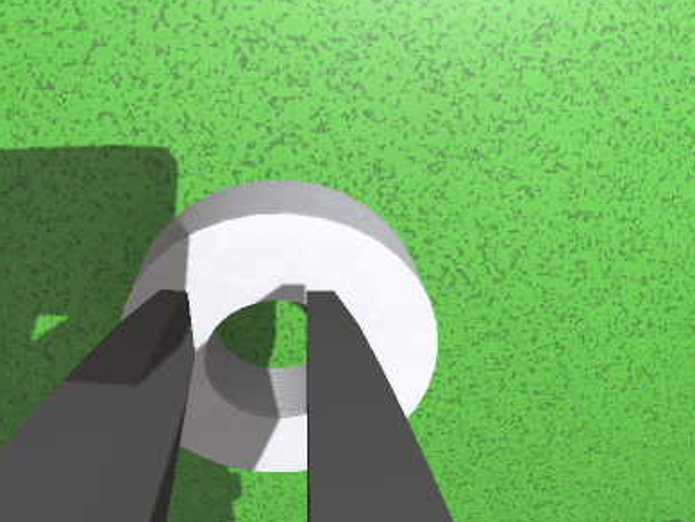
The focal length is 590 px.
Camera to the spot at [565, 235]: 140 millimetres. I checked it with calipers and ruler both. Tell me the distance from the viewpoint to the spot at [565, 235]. 140 millimetres
